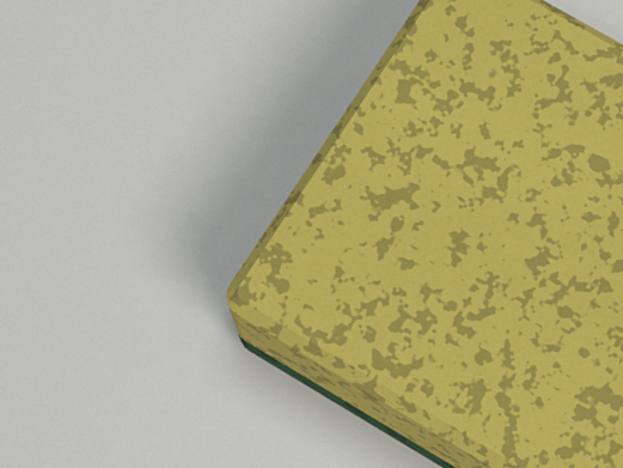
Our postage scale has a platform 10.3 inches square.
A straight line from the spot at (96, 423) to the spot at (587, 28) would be 4.3 inches long.
